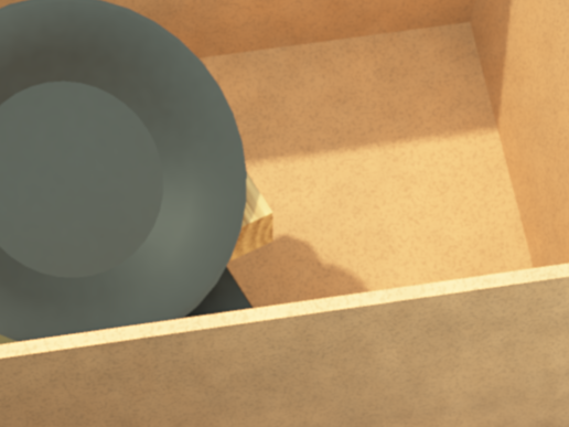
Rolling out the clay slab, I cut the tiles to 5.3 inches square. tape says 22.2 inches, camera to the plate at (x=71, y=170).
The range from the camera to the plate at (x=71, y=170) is 22.2 inches.
